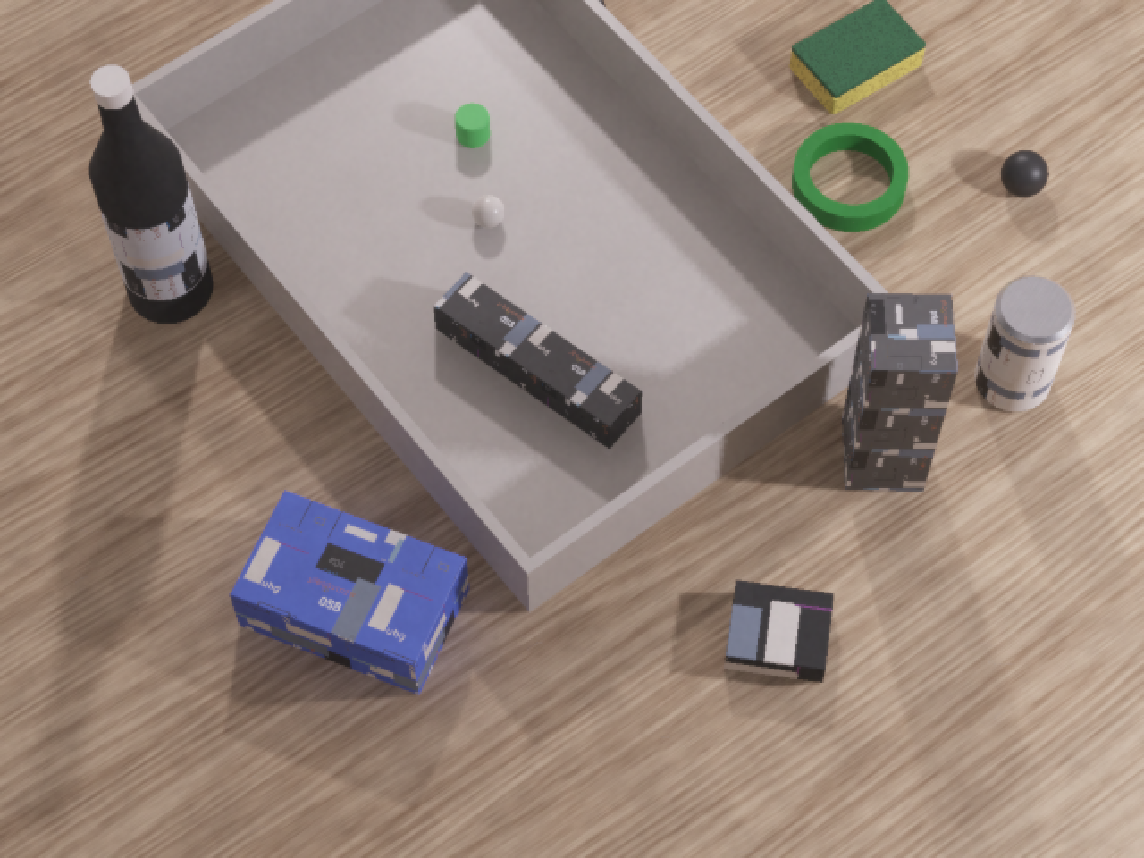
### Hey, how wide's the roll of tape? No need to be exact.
0.1 m

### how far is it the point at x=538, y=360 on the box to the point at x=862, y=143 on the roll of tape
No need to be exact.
0.4 m

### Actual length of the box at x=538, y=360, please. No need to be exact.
0.2 m

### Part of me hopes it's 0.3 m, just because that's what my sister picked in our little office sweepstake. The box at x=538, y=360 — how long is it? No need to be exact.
0.2 m

